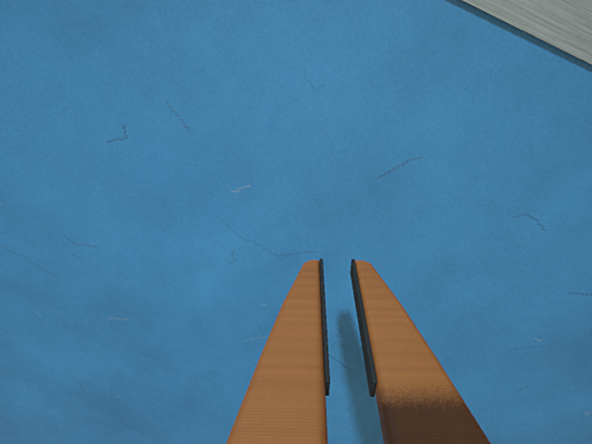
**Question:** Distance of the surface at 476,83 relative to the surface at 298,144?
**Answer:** Roughly 0.056 m.

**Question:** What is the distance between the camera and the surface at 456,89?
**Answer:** Maybe 0.097 m.

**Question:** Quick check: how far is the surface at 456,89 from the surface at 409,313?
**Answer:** They're about 0.095 m apart.

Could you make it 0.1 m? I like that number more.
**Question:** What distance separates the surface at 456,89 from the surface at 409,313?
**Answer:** I get 0.095 m.

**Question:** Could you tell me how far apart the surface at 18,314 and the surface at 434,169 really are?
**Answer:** Around 0.2 m, point to point.

